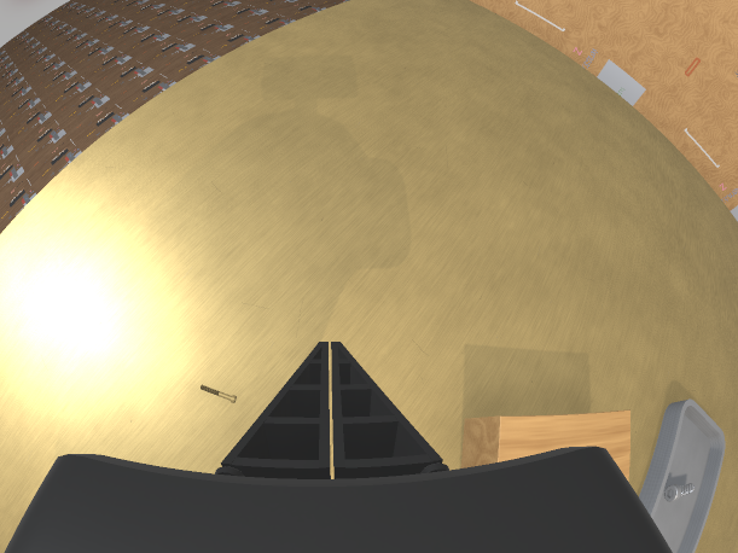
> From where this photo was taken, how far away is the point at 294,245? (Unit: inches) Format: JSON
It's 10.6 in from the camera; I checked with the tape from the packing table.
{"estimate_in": 10.6}
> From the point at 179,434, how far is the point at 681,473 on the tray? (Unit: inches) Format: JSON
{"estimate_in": 19.2}
